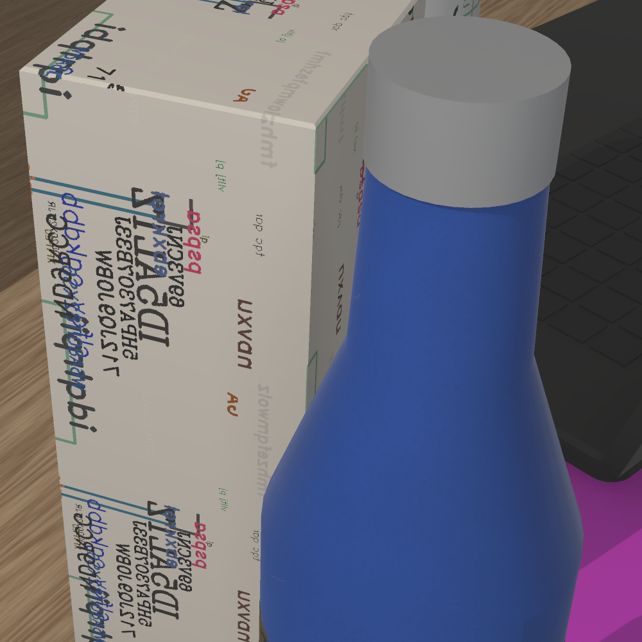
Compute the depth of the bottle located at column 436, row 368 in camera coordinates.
Approx. 22.3 cm.
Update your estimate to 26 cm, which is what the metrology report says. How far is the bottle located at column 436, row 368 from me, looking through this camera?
26 cm.
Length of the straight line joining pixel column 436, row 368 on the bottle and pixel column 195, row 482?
Approx. 14.6 cm.
